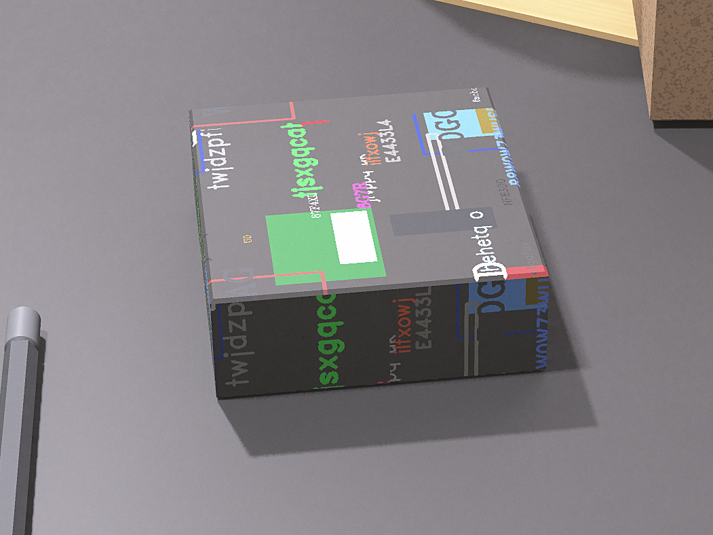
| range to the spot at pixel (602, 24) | 66 centimetres. |
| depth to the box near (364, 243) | 53 centimetres. |
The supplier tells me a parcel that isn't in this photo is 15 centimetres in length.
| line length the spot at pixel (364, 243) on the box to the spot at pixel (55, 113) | 14 centimetres. |
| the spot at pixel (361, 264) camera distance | 52 centimetres. |
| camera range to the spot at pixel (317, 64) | 65 centimetres. |
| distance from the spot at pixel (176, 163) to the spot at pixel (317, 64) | 6 centimetres. |
